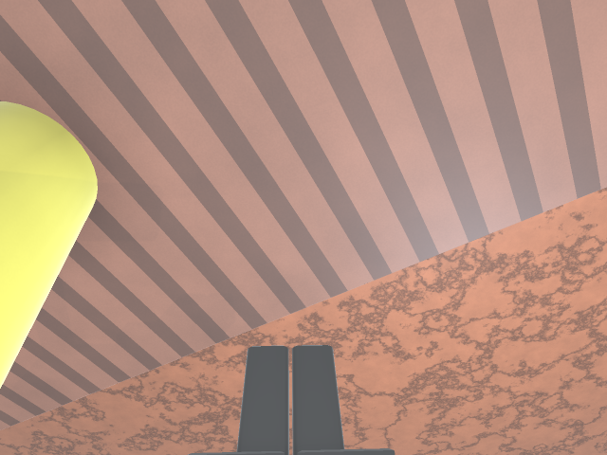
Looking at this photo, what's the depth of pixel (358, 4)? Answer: 148 millimeters.
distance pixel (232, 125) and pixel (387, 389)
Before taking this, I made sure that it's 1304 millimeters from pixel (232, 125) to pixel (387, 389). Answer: 1304 millimeters.
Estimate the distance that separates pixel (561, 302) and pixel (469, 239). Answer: 1101 millimeters.
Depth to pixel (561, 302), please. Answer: 1100 millimeters.
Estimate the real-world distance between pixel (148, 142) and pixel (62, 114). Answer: 35 millimeters.
